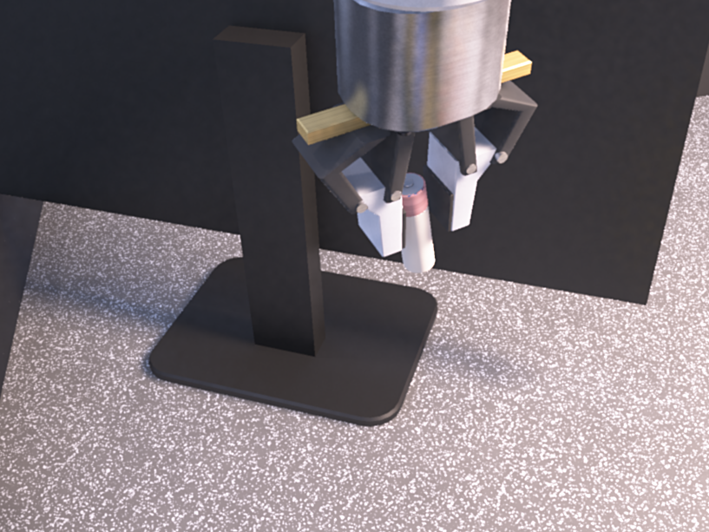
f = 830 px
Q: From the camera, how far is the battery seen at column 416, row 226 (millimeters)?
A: 353mm
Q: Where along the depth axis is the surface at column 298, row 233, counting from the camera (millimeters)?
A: 617mm
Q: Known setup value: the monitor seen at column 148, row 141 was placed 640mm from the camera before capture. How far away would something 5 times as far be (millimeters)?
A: 3200mm
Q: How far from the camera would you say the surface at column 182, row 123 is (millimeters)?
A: 619mm
